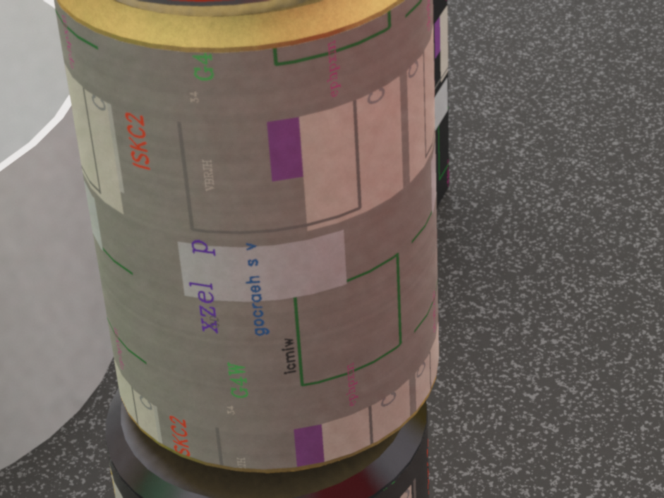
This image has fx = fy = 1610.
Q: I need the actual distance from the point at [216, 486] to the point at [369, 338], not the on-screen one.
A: 49 mm
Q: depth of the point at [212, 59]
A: 285 mm
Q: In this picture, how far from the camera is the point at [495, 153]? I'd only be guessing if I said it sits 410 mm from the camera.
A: 717 mm
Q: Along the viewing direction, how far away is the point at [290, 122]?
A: 294 mm
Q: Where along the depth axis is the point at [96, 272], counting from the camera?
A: 585 mm
